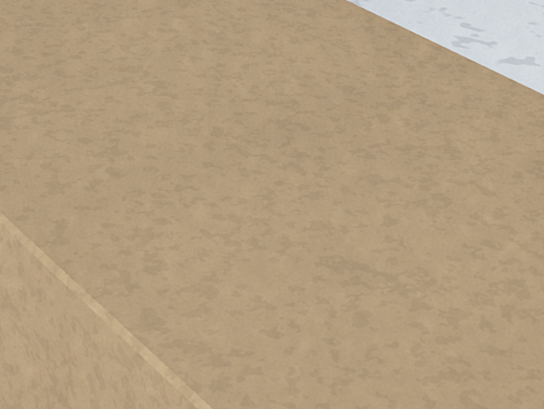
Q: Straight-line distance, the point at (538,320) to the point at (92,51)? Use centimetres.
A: 10.4
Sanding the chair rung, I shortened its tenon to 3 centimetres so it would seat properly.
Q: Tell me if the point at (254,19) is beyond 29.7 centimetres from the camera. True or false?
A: False
